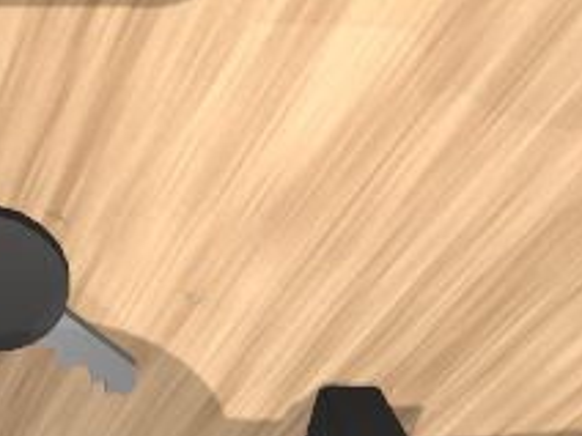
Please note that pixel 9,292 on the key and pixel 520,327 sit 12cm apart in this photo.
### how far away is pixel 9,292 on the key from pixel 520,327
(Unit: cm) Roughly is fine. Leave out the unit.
12

